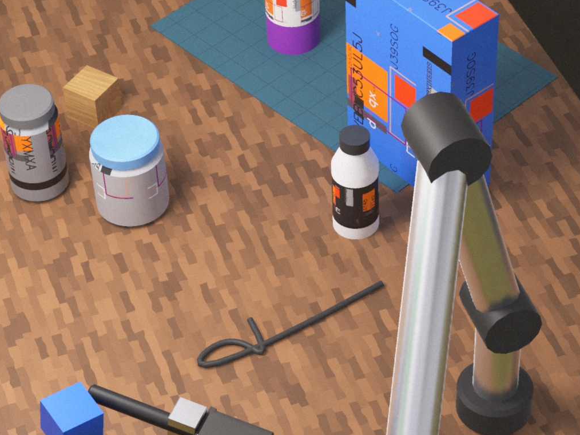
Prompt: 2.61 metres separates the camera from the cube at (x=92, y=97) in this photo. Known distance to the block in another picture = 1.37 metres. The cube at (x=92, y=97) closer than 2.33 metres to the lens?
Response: No

